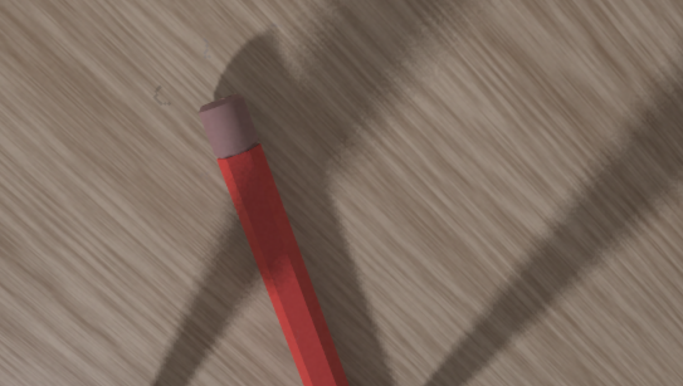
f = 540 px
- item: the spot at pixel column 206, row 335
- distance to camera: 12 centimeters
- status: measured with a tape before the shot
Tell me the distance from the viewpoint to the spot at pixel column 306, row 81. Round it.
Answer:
11 centimeters
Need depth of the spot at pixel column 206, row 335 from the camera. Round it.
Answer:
12 centimeters
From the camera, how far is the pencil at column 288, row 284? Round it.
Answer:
11 centimeters
